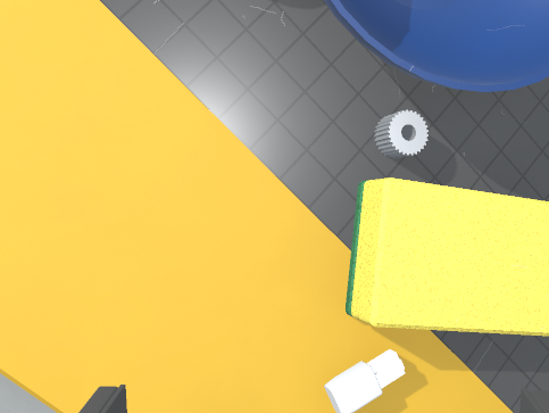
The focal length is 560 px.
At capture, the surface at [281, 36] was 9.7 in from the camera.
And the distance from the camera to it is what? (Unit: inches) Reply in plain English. The camera sees the surface at [281, 36] at a depth of 9.7 in.
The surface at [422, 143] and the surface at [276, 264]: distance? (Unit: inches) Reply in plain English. Taking depth into account, the surface at [422, 143] and the surface at [276, 264] are 3.3 in apart.
